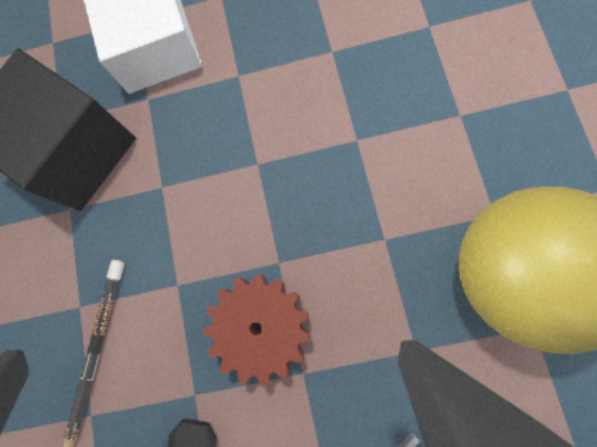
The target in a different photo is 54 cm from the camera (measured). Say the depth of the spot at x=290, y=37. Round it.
25 cm.
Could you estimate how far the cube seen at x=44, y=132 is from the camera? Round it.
19 cm.
